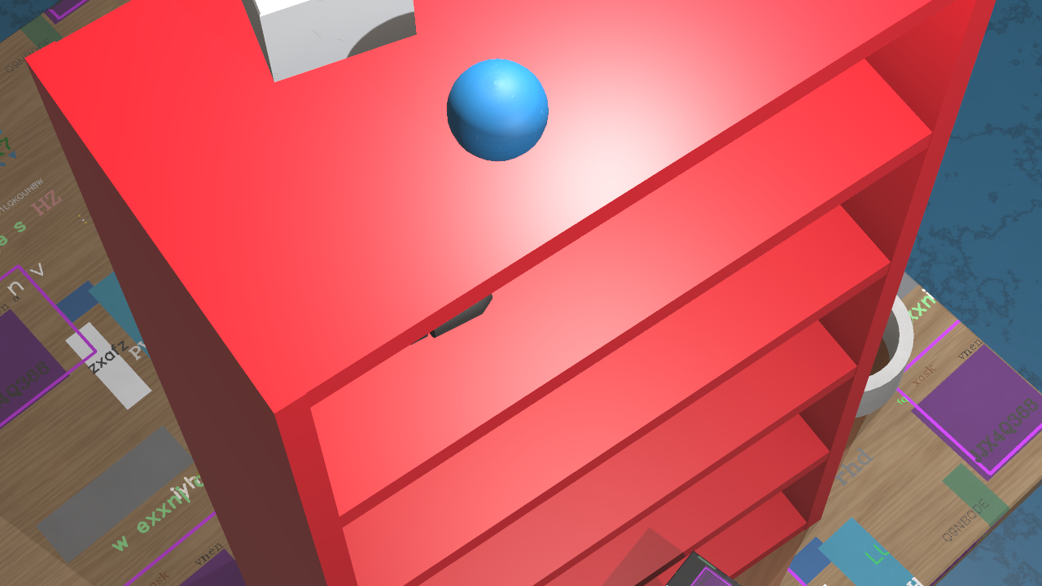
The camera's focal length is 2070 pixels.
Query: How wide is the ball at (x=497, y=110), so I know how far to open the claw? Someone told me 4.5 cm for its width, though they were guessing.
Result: around 3.9 cm
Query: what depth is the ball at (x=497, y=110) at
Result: around 78.6 cm
